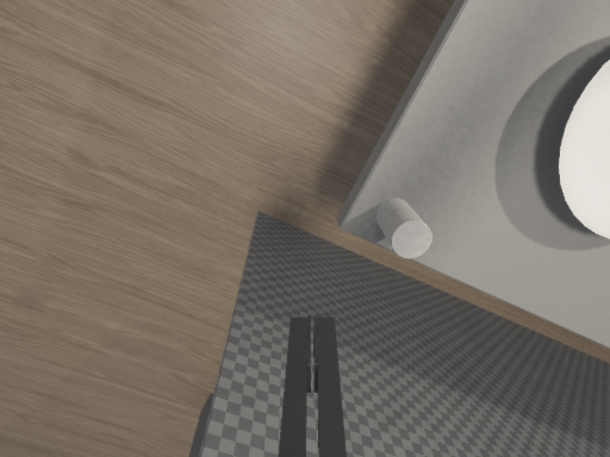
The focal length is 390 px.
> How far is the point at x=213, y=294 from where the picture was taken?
138.2 cm.
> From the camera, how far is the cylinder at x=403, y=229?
29.1 cm.
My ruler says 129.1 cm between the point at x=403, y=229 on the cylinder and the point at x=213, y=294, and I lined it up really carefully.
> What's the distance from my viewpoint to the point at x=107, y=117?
125.3 cm.
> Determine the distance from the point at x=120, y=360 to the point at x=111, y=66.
112.7 cm.
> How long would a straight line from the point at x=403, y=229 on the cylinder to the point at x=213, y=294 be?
129.1 cm.
